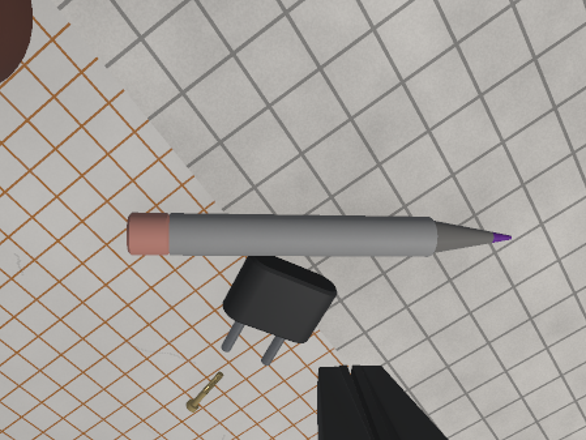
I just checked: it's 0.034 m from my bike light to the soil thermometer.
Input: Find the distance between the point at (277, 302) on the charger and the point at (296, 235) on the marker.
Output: Around 0.029 m.
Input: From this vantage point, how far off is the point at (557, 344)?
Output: Around 0.241 m.
